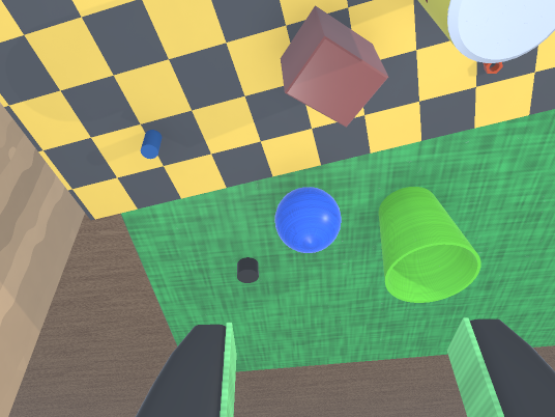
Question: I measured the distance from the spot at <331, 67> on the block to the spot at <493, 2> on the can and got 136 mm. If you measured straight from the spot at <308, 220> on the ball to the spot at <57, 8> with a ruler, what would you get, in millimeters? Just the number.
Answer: 322

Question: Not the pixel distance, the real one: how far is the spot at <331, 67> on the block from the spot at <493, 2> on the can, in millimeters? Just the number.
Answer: 136

